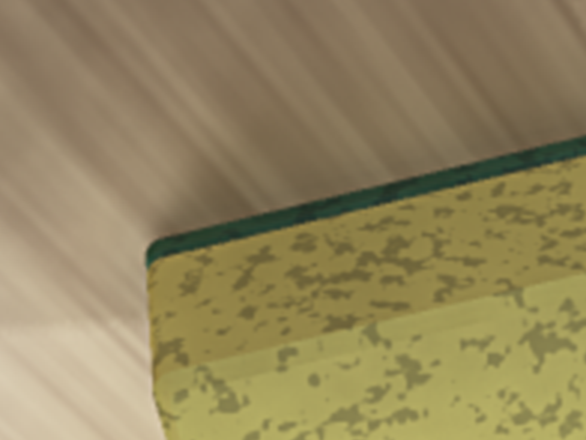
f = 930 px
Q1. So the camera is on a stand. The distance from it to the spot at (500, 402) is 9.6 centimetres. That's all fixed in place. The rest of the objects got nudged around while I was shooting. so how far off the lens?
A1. 9.6 centimetres

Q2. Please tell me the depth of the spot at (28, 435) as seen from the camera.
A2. ~12.6 centimetres

